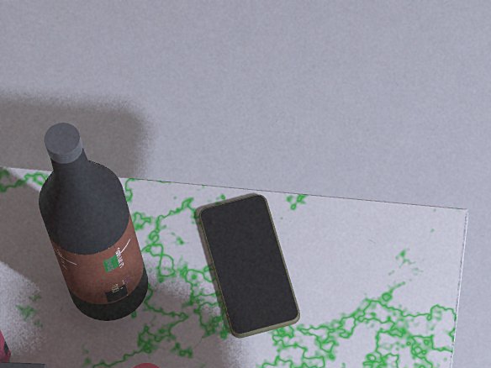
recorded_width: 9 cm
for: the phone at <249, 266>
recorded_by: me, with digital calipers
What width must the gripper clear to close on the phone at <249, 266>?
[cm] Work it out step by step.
True span = 9.0 cm (your figure)
Answer: 9.0 cm
